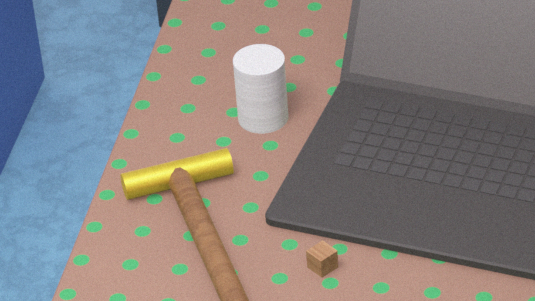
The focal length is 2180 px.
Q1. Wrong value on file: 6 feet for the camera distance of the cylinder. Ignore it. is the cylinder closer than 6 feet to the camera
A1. nope

